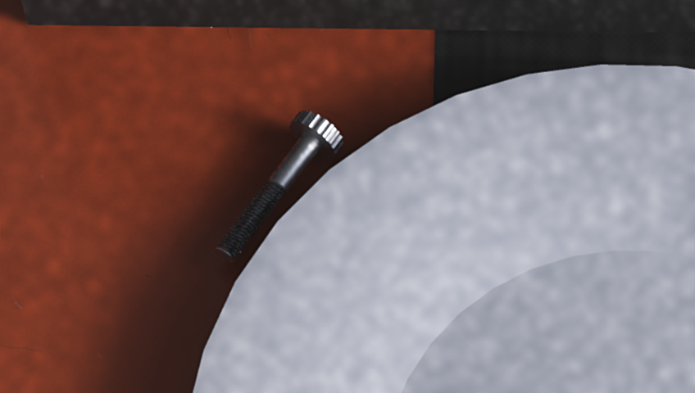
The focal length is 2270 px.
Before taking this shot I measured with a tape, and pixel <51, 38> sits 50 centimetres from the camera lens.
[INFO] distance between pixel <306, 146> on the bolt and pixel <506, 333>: 5.8 centimetres
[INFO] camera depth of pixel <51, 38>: 50 centimetres
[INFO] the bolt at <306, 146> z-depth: 47.8 centimetres
